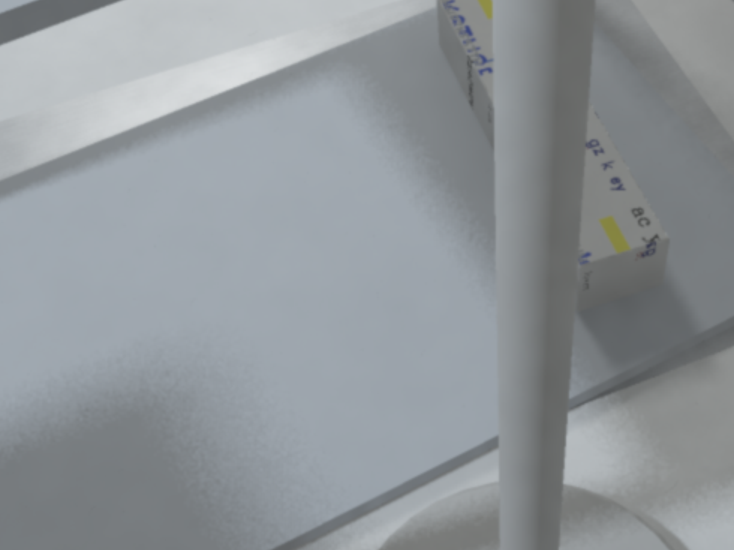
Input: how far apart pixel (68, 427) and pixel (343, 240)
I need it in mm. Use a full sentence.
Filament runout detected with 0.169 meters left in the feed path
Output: Between pixel (68, 427) and pixel (343, 240), the distance is 157 mm.
